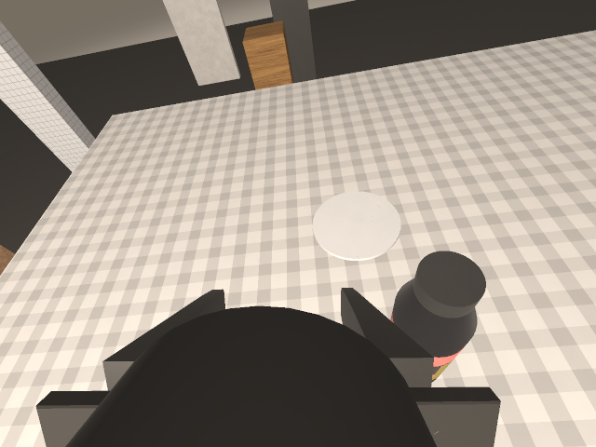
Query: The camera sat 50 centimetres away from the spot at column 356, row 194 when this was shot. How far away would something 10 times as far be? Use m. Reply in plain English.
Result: That would be 5 m.
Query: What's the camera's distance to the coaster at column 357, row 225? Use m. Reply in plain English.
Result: The coaster at column 357, row 225 has a depth from the camera of 0.457 m.
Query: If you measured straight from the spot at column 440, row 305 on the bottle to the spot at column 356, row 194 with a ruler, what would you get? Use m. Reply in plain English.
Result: Between the spot at column 440, row 305 on the bottle and the spot at column 356, row 194, the distance is 0.327 m.
